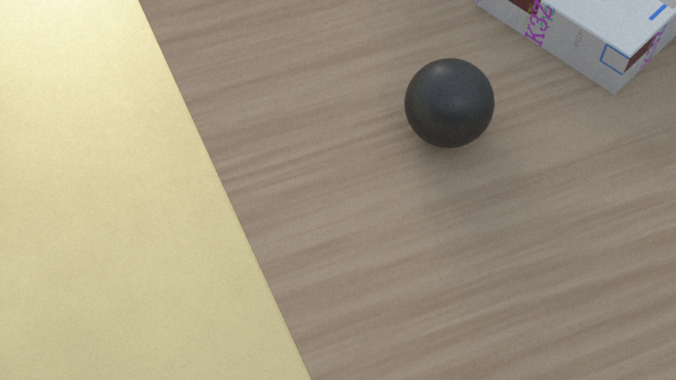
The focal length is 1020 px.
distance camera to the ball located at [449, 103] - 43.3 cm
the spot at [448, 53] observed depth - 49.8 cm
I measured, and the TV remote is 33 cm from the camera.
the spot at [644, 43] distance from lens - 47.2 cm
